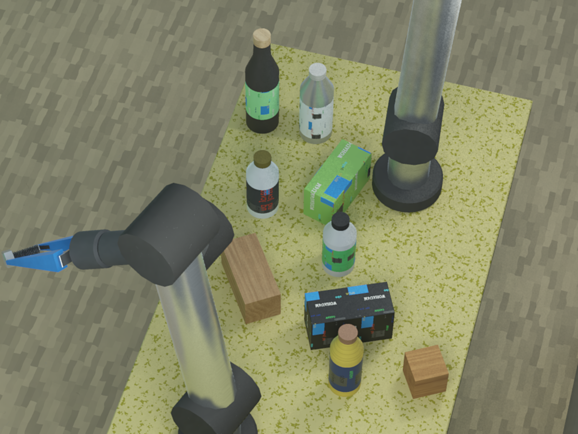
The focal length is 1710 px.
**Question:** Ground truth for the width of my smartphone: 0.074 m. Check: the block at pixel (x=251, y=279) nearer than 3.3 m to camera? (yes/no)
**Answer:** yes

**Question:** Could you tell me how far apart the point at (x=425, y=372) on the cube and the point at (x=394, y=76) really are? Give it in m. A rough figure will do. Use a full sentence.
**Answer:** A string stretched from the point at (x=425, y=372) on the cube to the point at (x=394, y=76) would measure 0.7 m.

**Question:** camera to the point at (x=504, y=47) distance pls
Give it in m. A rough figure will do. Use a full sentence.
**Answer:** The distance between the lens and the point at (x=504, y=47) is 4.2 m.

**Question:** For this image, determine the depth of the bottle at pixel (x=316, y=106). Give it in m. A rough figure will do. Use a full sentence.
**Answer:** The z-distance from the camera to the bottle at pixel (x=316, y=106) is 3 m.

